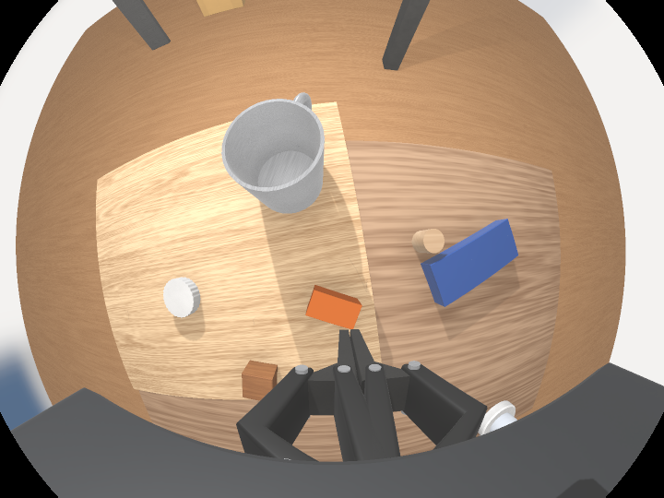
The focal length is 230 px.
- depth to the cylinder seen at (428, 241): 9.8 inches
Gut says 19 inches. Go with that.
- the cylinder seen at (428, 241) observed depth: 9.8 inches
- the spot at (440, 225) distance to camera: 11.3 inches
